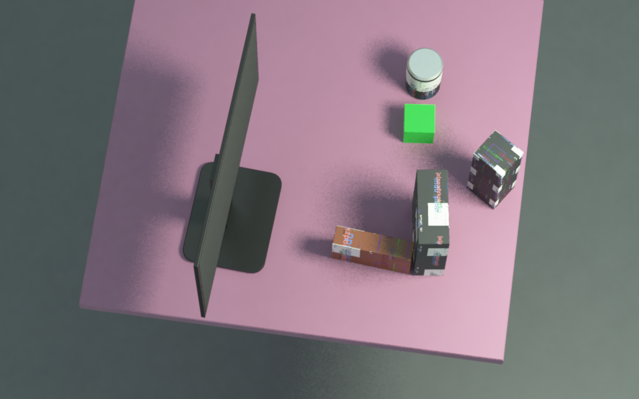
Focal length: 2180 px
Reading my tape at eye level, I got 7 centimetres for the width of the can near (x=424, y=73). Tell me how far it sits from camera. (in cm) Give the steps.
Actual span: about 7.0 cm, as given
Edges: (406, 71), (441, 76)
Span in the image = sqrt((441 - 406)^2 + (76 - 71)^2) = 35 px
Depth = focal length * actual span / span in the image = 2180 * 7.0 / 35 = 436.0 cm
